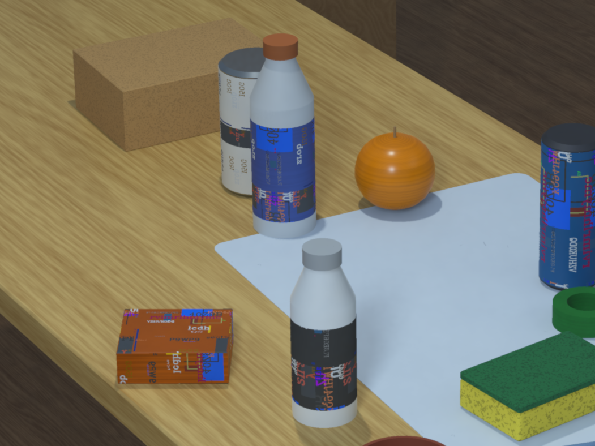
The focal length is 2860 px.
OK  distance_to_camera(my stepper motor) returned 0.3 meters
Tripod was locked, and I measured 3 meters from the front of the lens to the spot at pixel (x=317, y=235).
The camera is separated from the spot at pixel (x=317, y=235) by 3 meters.
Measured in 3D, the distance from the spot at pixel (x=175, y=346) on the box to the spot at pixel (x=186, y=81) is 0.6 meters.
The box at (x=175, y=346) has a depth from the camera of 2.7 meters.
